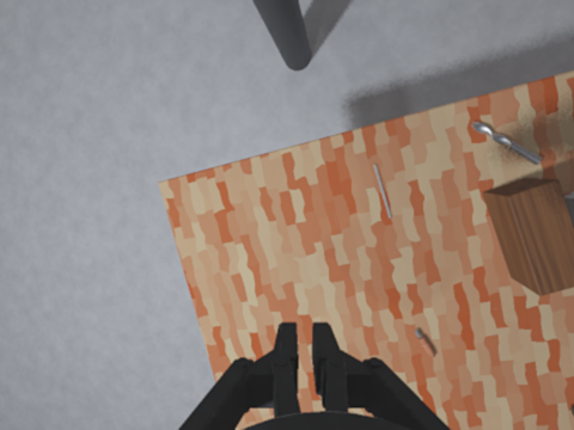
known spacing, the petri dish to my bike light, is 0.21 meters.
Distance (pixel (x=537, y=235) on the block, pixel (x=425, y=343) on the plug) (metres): 0.178
